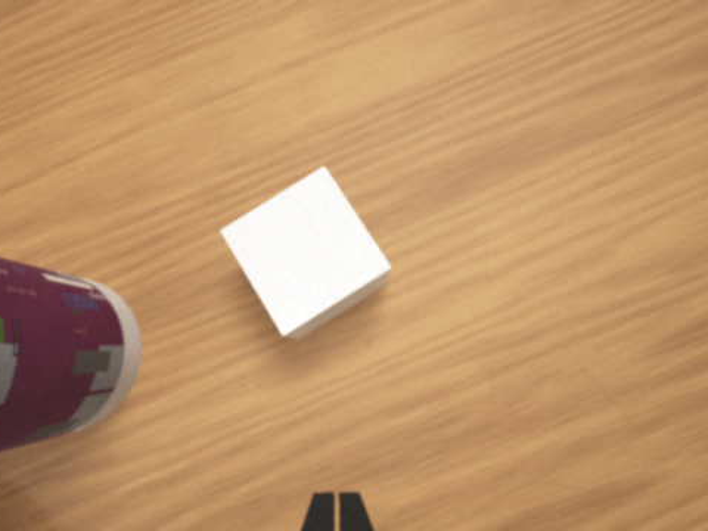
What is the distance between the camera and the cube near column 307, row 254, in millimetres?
167 mm

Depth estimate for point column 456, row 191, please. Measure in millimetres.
212 mm

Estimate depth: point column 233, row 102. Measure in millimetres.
221 mm

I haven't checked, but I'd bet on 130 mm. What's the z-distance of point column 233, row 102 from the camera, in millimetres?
221 mm

